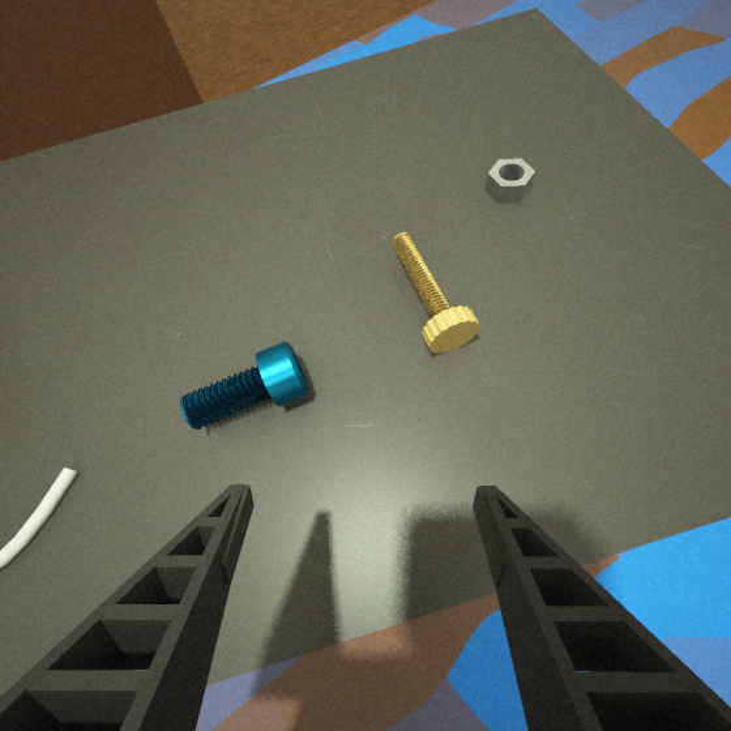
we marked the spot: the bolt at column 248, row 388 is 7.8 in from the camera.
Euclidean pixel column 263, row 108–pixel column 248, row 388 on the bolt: 11 in
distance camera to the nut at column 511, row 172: 10.4 in
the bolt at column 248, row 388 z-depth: 7.8 in
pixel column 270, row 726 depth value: 6.1 in
